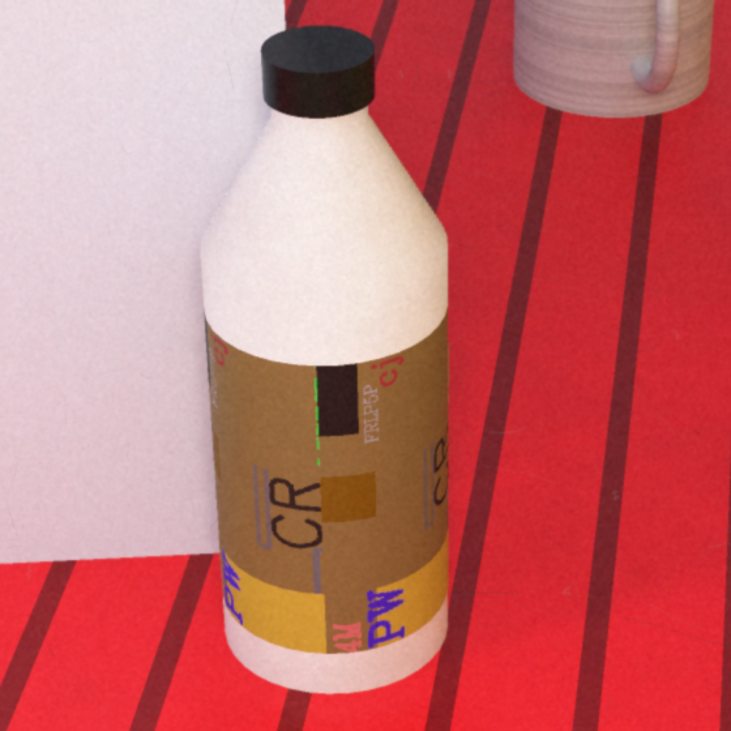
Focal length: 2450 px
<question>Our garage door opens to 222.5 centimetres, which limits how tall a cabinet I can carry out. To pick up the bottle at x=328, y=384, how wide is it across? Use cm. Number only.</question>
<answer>6.6</answer>
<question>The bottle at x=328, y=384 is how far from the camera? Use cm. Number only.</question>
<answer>66.4</answer>
